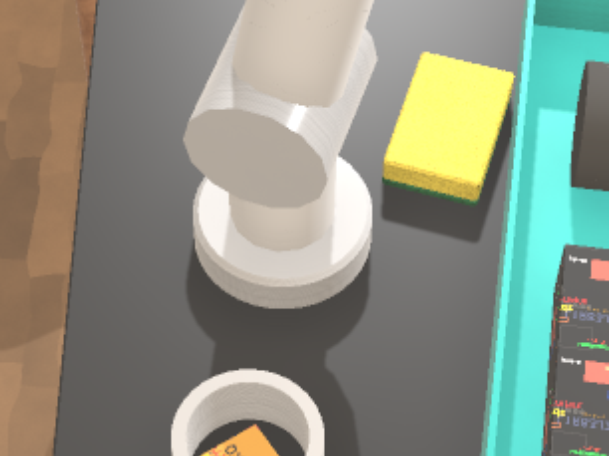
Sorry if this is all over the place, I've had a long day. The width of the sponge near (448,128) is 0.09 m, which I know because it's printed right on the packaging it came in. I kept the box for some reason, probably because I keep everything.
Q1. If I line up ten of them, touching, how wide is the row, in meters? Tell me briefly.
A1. That would be 0.9 m.

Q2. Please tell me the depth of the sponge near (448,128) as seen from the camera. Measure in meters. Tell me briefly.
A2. In camera coordinates, the sponge near (448,128) has a depth of 1.6 m.

